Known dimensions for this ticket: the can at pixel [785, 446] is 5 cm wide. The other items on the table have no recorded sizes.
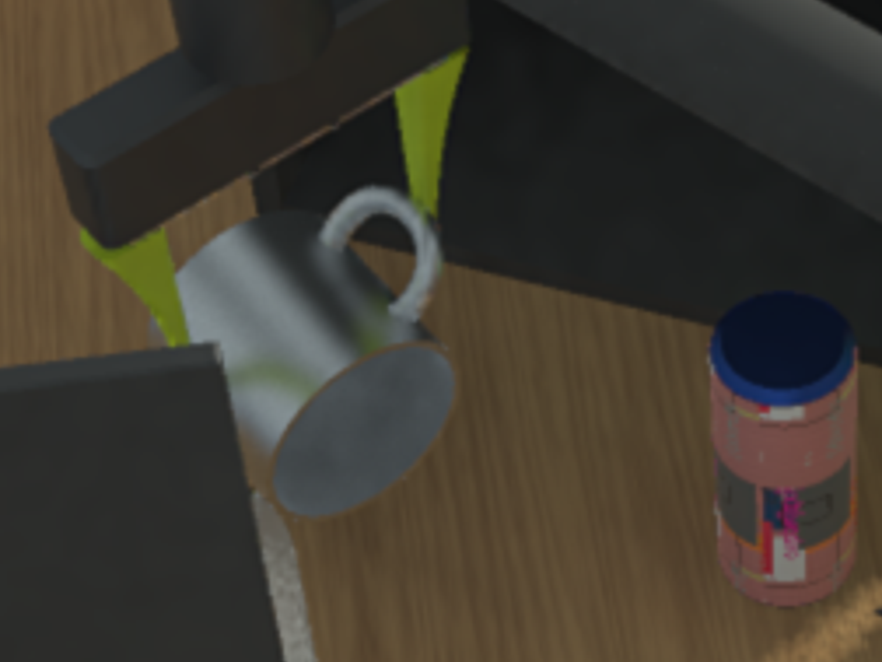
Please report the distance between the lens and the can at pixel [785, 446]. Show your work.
Actual size = 5.0 cm (from the question)
Edge pixels: (715, 448), (855, 448)
Size in the image = 855 - 715 = 140 px
Focal length: about 3870 px
Depth = focal length * actual size / size in the image = 3870 * 5.0 / 140 = 138.2 cm
